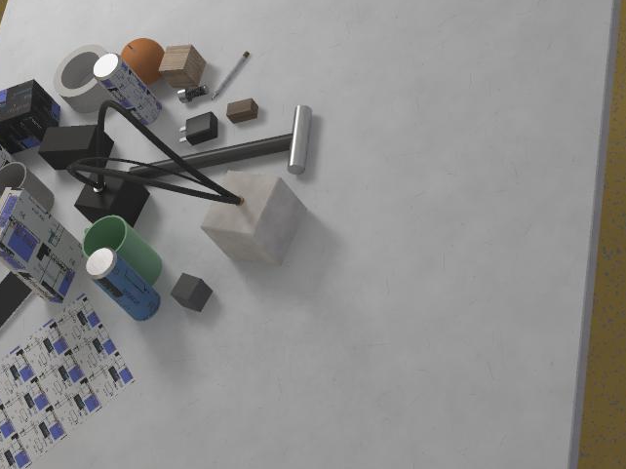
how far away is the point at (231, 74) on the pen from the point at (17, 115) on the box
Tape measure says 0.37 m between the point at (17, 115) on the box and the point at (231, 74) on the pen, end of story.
0.37 m
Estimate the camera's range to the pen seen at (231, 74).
2.84 m
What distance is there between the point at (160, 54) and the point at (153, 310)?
0.48 m
